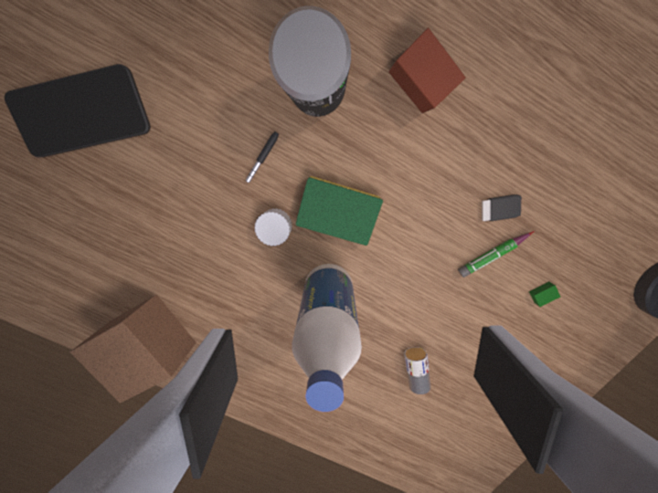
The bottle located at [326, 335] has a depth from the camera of 268 millimetres.
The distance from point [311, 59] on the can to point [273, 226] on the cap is 195 millimetres.
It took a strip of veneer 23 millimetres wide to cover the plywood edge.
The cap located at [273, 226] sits 374 millimetres from the camera.
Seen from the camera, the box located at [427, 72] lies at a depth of 300 millimetres.
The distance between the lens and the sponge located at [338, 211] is 367 millimetres.
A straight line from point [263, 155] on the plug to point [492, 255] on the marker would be 324 millimetres long.
